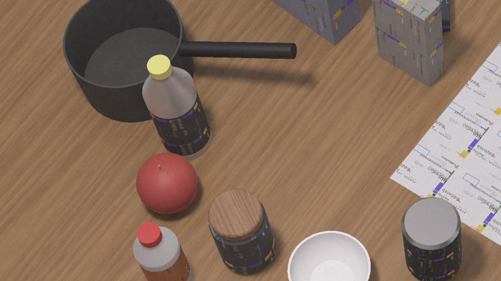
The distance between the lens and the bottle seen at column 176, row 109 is 1.74 metres.
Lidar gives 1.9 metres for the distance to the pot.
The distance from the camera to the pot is 1.9 metres.
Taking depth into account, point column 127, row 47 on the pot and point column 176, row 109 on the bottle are 0.25 metres apart.
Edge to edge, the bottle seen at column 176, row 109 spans 0.07 metres.
